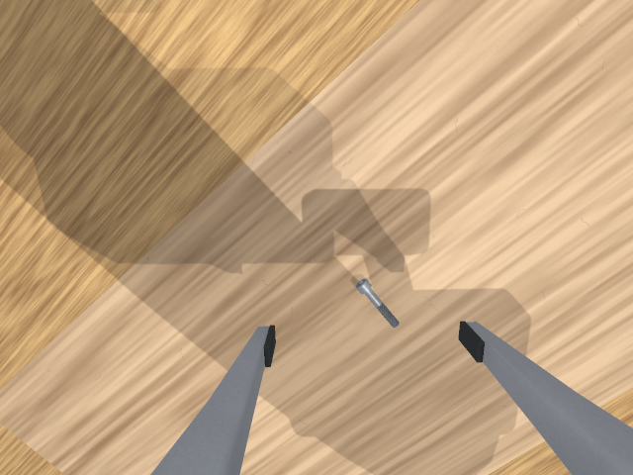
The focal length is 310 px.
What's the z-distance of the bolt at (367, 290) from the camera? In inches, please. Estimated at 5.5 in.
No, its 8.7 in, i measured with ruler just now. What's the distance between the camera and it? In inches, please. 8.7 in from the camera.
